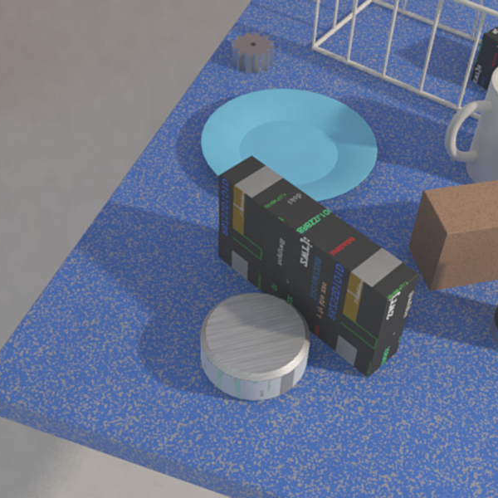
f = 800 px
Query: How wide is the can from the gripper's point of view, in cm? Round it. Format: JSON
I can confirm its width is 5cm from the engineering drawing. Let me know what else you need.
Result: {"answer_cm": 5}
